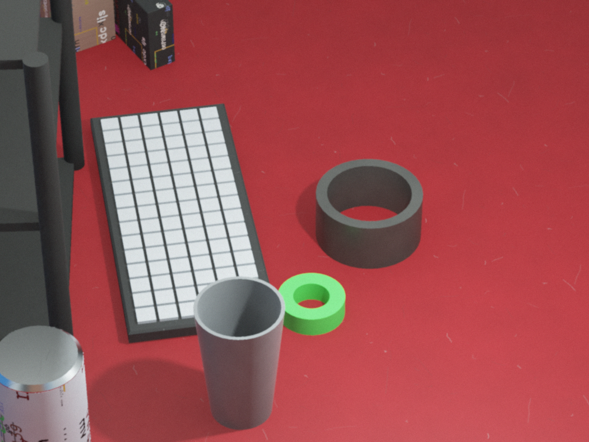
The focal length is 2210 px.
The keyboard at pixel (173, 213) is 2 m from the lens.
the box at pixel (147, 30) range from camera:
2.16 m
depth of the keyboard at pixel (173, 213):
2 m
